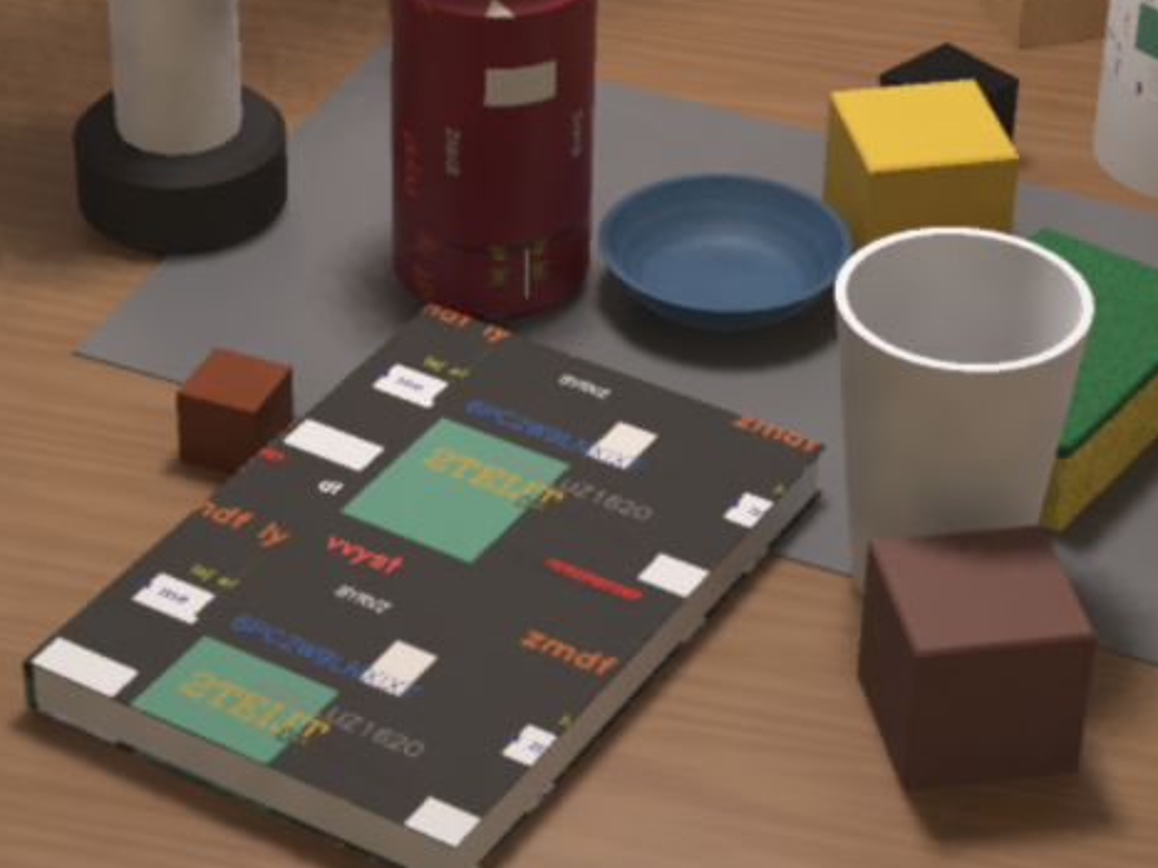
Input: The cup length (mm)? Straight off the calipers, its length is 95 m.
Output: Roughly 95 mm. The 95 m figure must have the wrong number or unit.
